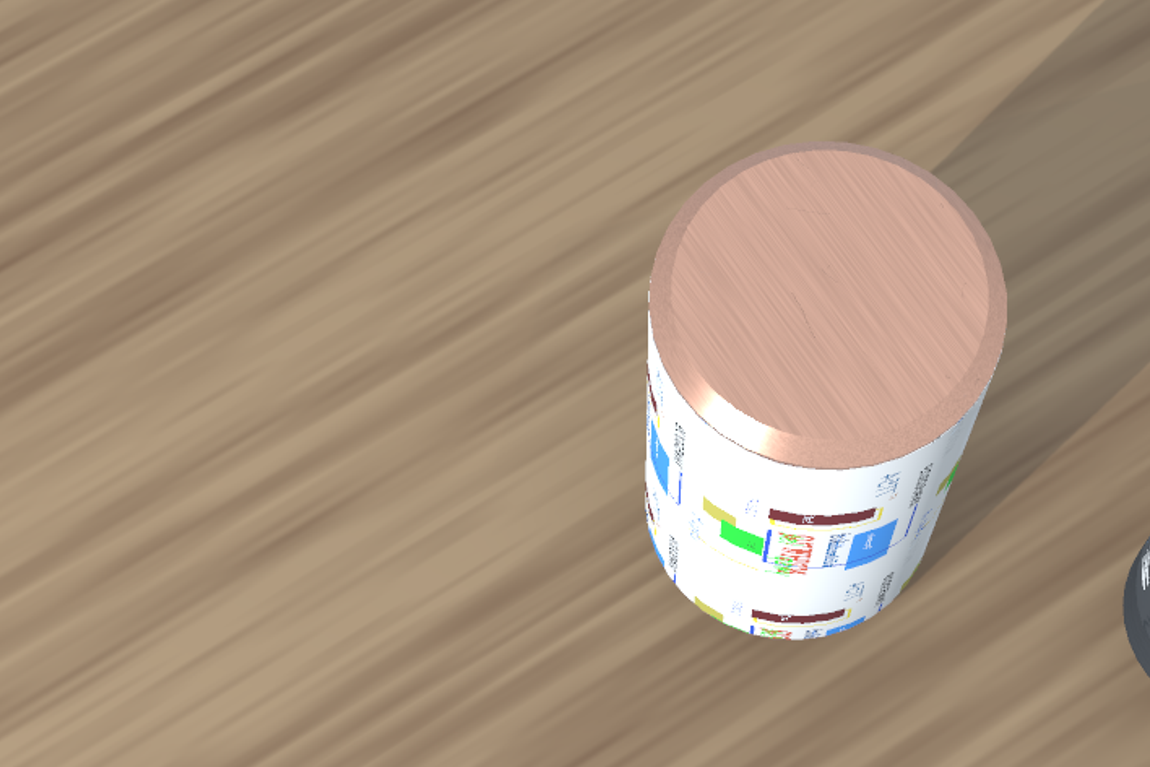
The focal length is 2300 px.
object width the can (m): 0.06
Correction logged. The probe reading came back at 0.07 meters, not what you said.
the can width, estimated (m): 0.07
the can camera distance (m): 0.46
